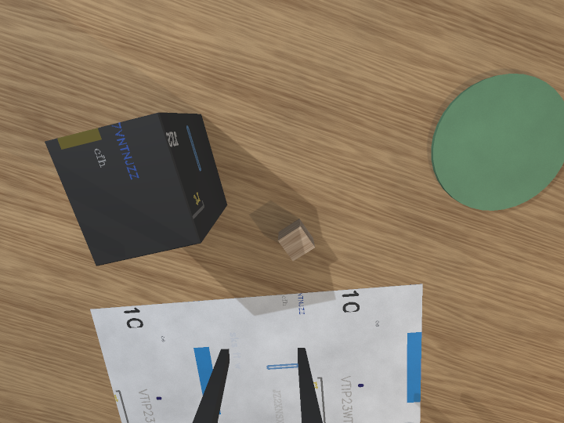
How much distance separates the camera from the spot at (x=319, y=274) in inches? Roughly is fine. 11 in.
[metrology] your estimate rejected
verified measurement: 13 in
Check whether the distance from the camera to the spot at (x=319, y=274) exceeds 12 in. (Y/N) Y.
